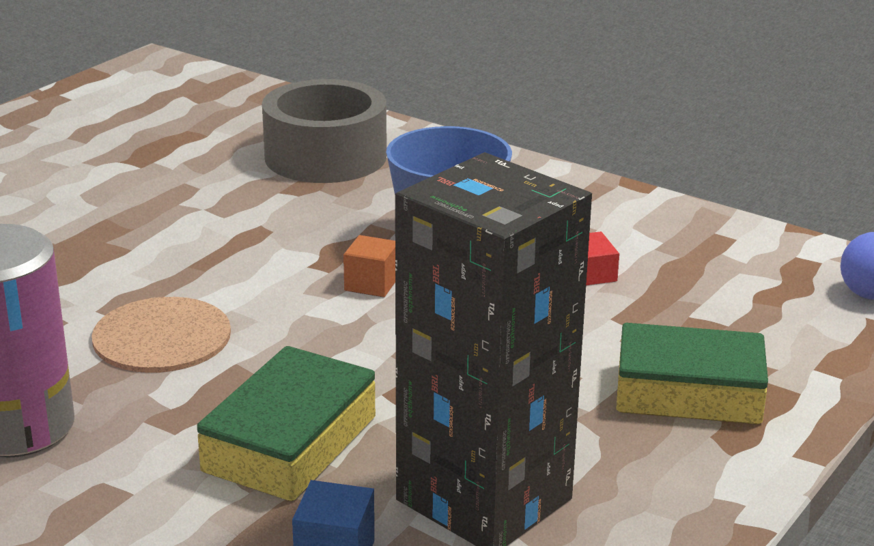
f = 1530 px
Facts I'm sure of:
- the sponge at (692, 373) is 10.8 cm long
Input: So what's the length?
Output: 10.8 cm
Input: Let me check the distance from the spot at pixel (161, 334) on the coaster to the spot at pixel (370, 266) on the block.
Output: 18.3 cm
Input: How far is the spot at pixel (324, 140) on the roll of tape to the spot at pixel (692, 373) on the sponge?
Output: 49.8 cm
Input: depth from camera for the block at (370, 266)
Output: 128.8 cm
